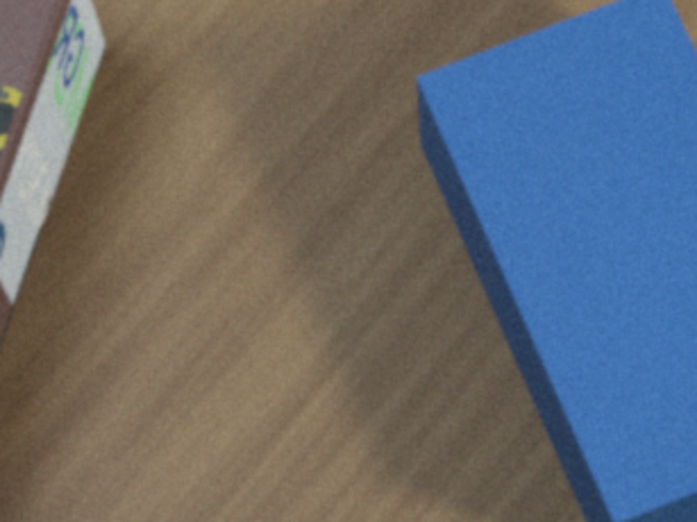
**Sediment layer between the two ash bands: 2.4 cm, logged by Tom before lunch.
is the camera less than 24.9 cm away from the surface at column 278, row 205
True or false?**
False

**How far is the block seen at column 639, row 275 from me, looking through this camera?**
34.7 cm

